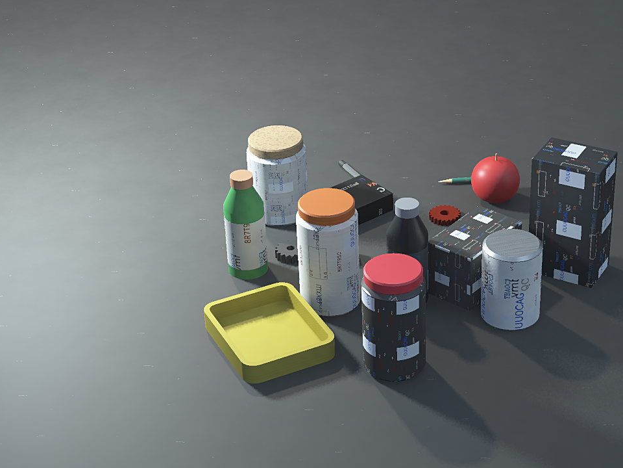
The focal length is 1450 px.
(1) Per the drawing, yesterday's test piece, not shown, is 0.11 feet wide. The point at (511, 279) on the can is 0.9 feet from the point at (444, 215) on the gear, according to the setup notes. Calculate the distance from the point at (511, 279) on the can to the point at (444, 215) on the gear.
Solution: 0.9 feet.
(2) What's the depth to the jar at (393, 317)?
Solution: 5.2 feet.
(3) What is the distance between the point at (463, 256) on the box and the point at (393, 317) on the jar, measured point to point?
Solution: 0.6 feet.
